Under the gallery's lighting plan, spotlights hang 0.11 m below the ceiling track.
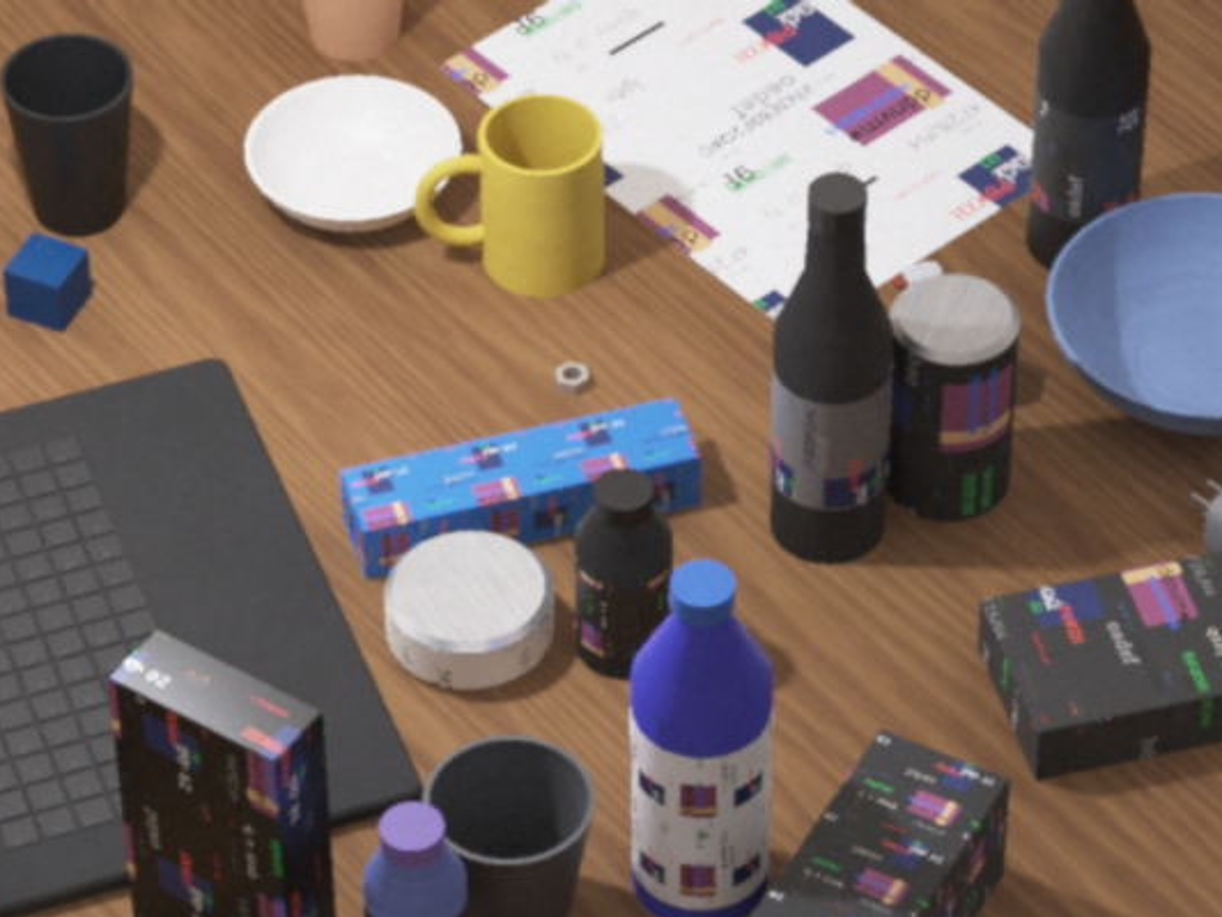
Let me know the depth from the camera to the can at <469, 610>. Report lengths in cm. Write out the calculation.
Real size ~ 8.3 cm
Edge pixels: (387, 610), (552, 610)
Size in pixels = 552 - 387 = 165 px
Focal length ~ 5510 px
Distance = focal length * real size / size in pixels = 5510 * 8.3 / 165 = 277.2 cm
